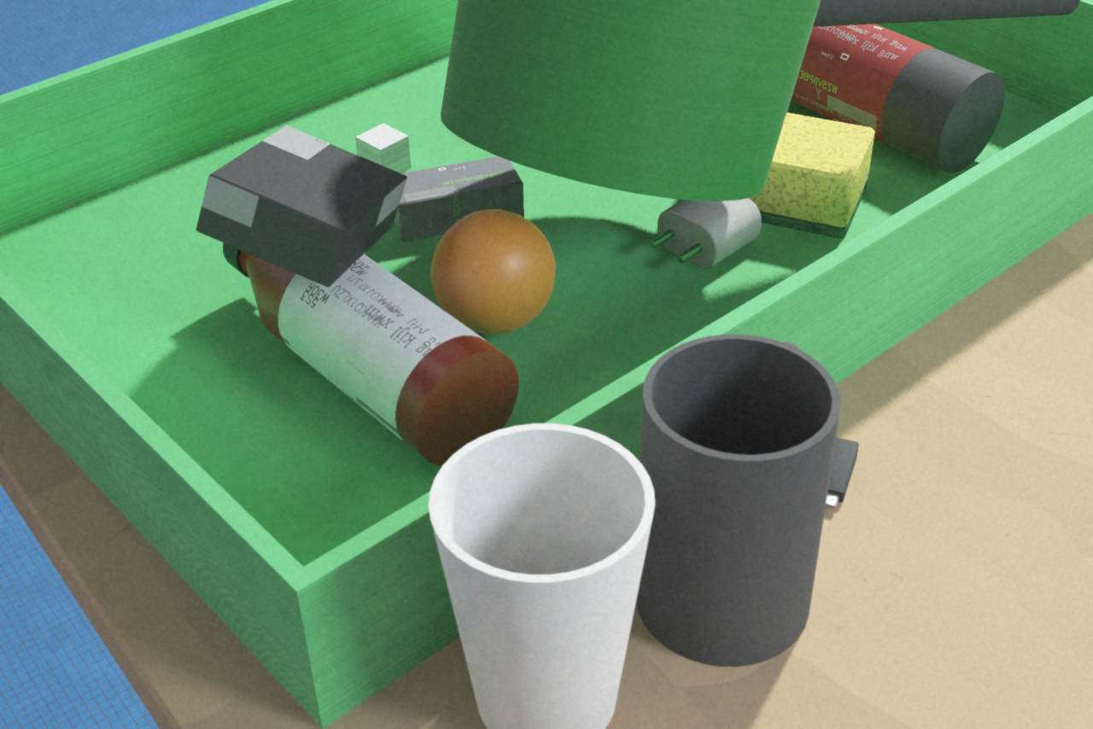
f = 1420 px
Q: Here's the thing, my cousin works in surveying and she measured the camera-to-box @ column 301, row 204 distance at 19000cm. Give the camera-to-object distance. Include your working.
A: 19000cm can't be right, so I'll go by the picture.
True span ≈ 8.3 cm
Endpoints: (218, 169), (380, 237)
Span in pixels = sqrt((380 - 218)^2 + (237 - 169)^2) = 176 px
Depth = focal length * true span / span in pixels = 1420 * 8.3 / 176 = 67.0 cm
